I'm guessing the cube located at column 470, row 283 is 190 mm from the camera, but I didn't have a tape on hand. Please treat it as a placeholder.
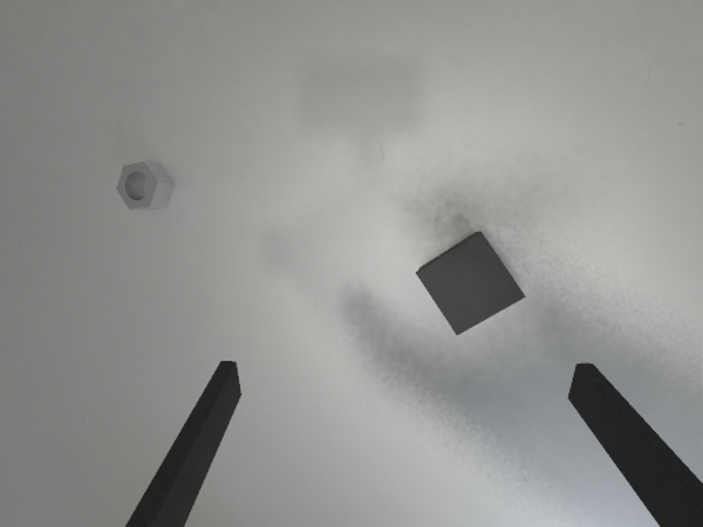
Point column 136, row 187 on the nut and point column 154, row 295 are 67 mm apart.
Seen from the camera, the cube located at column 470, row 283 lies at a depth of 155 mm.
